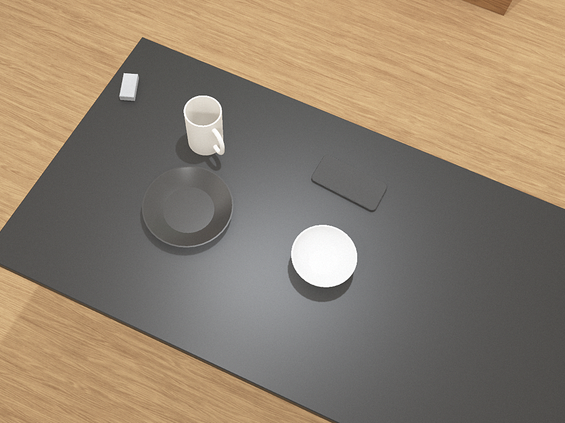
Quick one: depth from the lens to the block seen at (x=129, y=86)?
136 cm
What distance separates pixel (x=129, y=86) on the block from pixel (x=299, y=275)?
59.7 cm
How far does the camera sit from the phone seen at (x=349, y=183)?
129.9 cm
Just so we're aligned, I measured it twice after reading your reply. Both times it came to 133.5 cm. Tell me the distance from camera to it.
133.5 cm
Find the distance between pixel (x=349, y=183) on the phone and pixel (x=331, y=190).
4.5 cm
